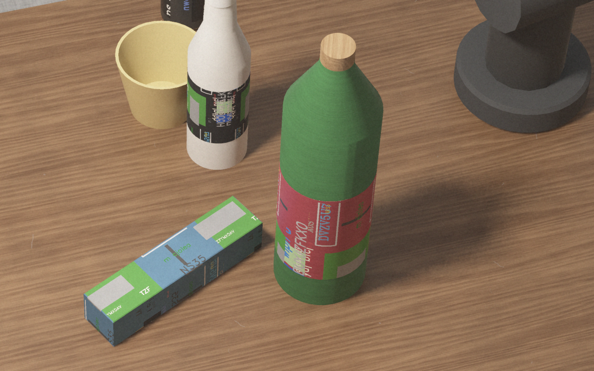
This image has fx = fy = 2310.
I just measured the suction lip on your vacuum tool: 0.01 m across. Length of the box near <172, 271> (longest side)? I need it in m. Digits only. 0.19
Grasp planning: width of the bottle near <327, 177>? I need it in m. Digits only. 0.09
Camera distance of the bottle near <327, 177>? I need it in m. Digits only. 2.03
